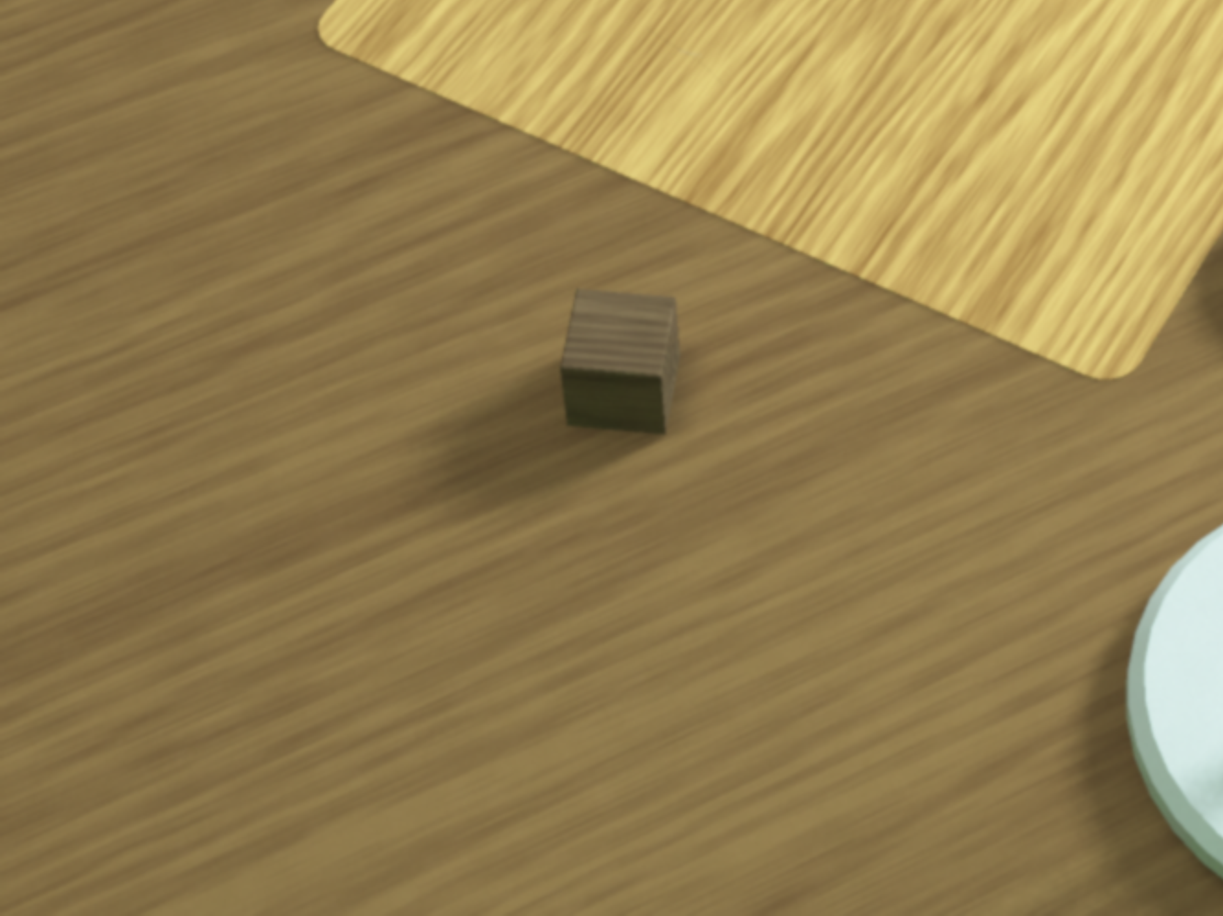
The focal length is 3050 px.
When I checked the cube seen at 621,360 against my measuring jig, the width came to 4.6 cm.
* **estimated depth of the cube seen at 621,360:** 123.2 cm
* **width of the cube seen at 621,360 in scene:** 4.6 cm
